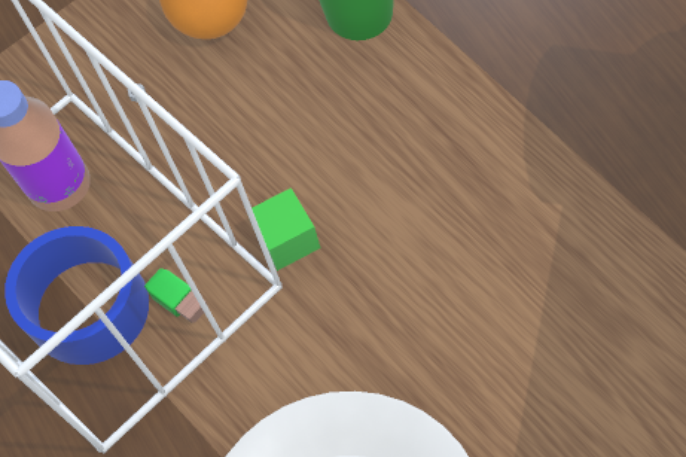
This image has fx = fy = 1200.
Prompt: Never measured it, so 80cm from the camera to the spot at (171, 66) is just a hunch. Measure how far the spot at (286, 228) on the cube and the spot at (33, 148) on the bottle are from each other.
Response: 18.7cm

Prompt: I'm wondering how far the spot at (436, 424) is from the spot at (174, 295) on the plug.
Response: 22.1cm

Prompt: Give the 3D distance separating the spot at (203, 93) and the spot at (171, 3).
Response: 7.4cm

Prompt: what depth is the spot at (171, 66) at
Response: 102.2cm

